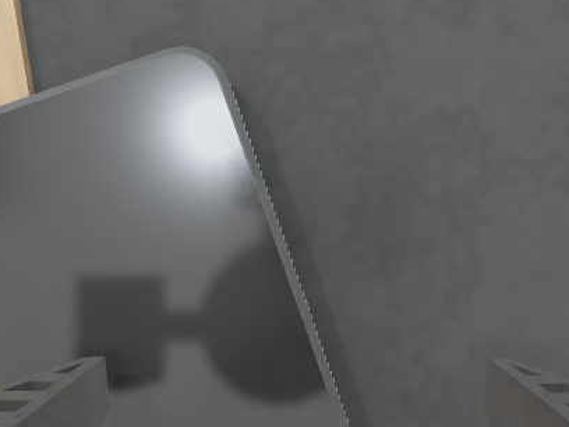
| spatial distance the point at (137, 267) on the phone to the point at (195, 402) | 3.3 centimetres |
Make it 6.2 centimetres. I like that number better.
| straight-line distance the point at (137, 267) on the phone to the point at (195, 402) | 3.3 centimetres |
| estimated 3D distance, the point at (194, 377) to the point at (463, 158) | 8 centimetres |
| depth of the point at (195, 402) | 10.5 centimetres |
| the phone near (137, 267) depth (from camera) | 10.2 centimetres |
